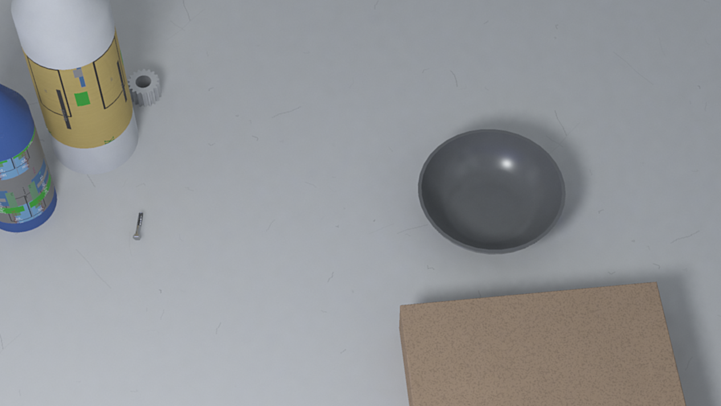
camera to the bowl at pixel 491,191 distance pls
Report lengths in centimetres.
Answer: Roughly 130 centimeters
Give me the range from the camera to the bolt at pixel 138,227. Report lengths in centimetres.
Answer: Roughly 128 centimeters
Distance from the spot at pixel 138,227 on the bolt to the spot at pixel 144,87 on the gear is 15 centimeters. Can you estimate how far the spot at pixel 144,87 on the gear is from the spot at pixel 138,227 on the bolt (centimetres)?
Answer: 15 centimeters
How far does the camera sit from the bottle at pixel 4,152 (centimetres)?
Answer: Roughly 129 centimeters
